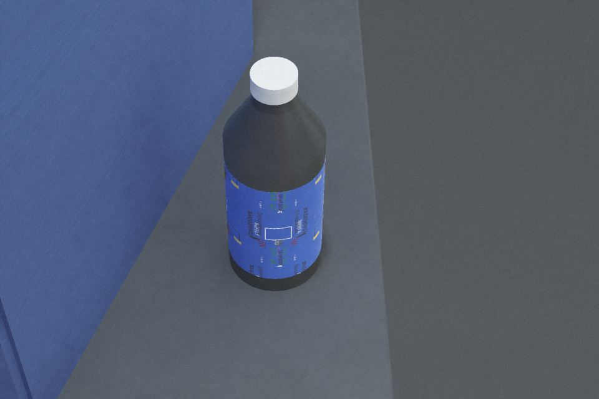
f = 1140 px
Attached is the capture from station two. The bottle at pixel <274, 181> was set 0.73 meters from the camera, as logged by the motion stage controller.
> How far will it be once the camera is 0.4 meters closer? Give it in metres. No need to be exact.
0.33
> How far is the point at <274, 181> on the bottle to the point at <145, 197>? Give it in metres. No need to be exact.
0.13
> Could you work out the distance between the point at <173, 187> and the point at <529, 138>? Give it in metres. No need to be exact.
1.28
